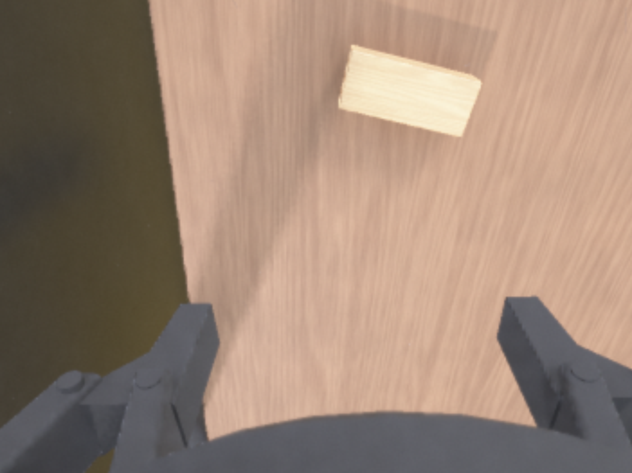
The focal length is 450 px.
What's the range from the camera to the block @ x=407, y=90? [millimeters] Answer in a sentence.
The block @ x=407, y=90 is at a depth of 289 mm.
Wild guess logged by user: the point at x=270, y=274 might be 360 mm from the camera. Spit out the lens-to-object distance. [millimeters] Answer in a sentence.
The point at x=270, y=274 has a depth from the camera of 393 mm.
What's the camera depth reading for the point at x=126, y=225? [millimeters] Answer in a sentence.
Measured from the camera, the point at x=126, y=225 is 1067 mm away.
